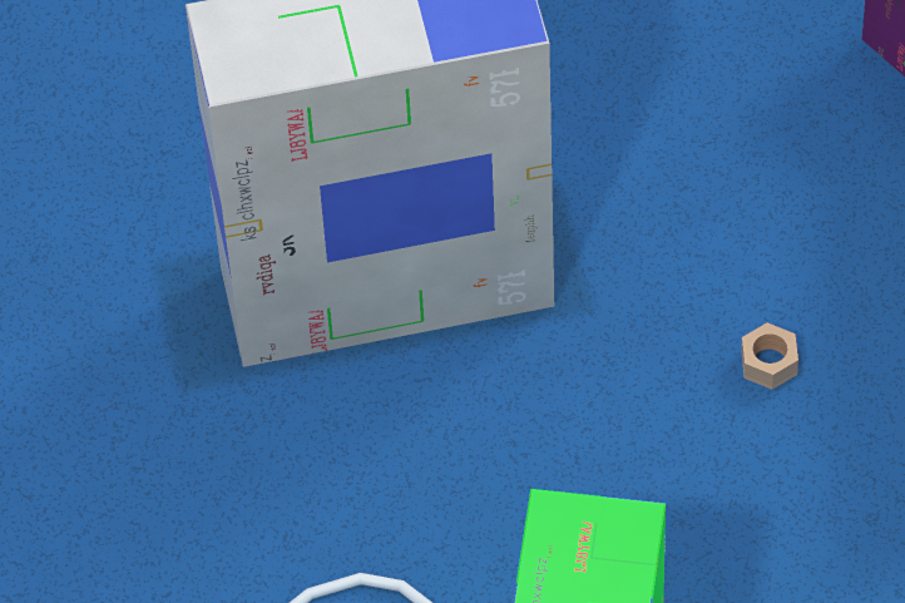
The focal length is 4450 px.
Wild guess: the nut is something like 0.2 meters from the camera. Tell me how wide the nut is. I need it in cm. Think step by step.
Distance from the camera ≈ 213.1 cm
Edges: (742, 359), (796, 352)
Size in pixels = √((796 − 742)² + (359 − 352)²) = 54 px
Actual size = distance from the camera × size in pixels / focal length = 213.1 × 54 / 4450 = 2.6 cm
